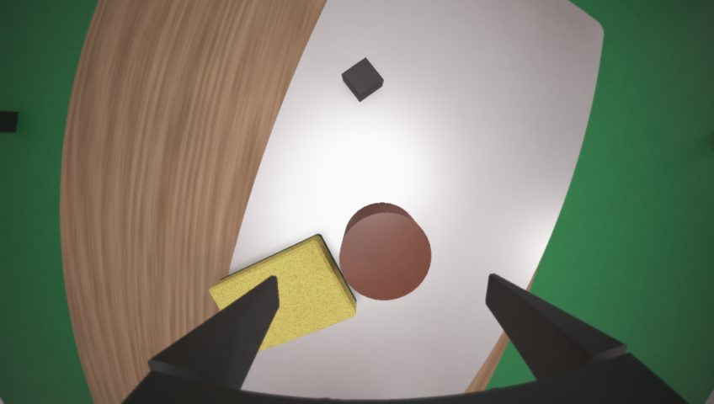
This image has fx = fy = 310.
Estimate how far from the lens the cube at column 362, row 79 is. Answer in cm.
20.8 cm

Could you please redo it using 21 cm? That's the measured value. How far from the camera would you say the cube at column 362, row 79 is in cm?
21 cm

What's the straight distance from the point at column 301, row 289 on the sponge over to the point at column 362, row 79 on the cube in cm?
16.4 cm

